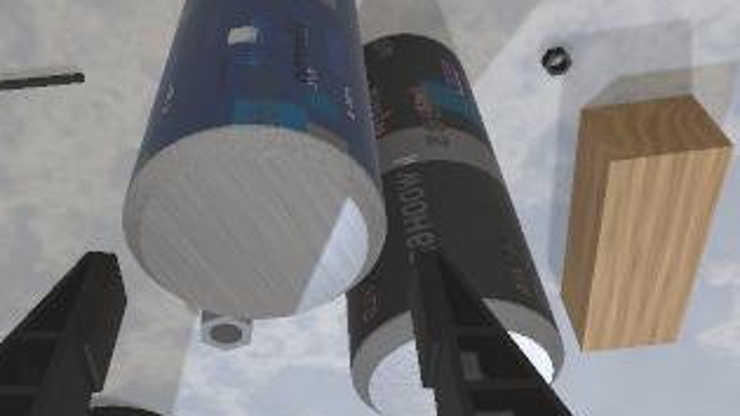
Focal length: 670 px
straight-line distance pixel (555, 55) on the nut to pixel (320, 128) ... 0.162 metres
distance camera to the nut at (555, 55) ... 0.259 metres
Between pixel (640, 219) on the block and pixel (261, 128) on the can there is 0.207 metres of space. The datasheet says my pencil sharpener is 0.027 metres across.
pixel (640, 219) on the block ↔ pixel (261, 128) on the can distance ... 0.207 metres
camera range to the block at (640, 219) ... 0.28 metres
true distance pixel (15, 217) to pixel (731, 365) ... 0.404 metres
